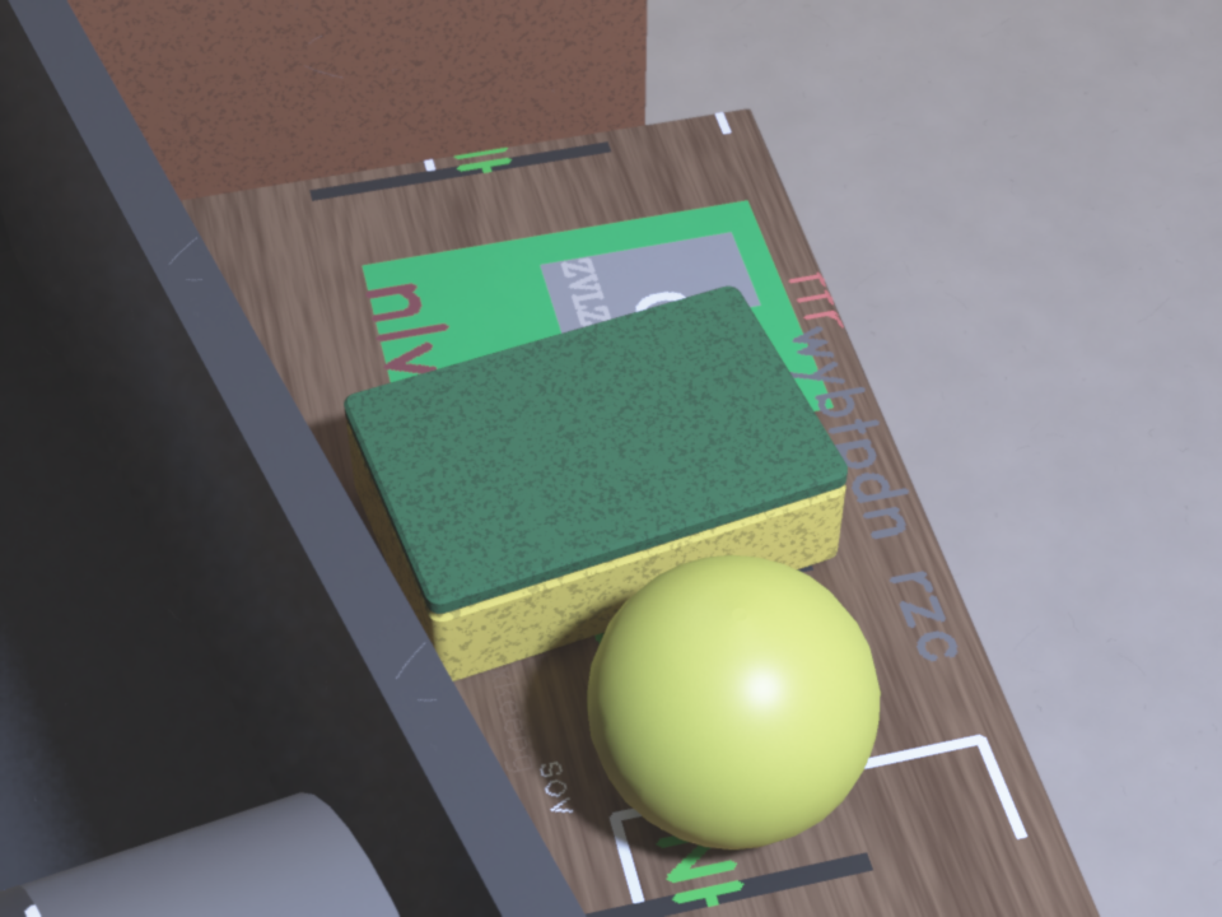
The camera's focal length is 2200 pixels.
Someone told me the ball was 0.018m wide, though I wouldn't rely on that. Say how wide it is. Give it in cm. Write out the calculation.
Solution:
Depth ≈ 49.0 cm
Edge pixels: (588, 702), (878, 702)
Size in the image = 878 - 588 = 290 px
True size = depth * size in the image / focal length = 49.0 * 290 / 2200 = 6.5 cm
